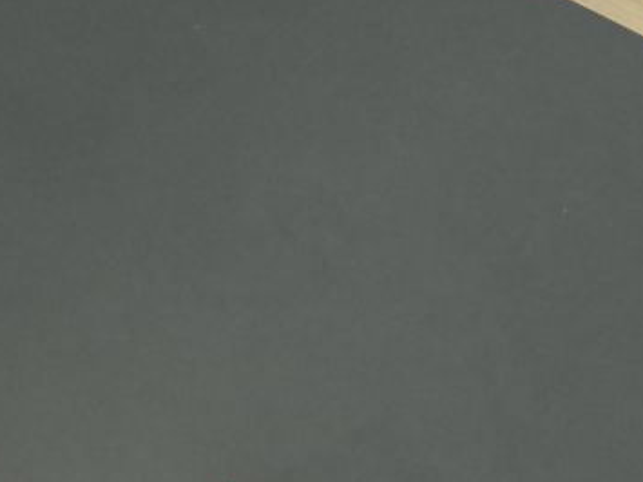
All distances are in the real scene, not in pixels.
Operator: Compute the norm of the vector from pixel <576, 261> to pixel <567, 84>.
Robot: Around 124 mm.
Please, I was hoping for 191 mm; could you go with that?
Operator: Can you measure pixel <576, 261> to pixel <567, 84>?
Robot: ~124 mm
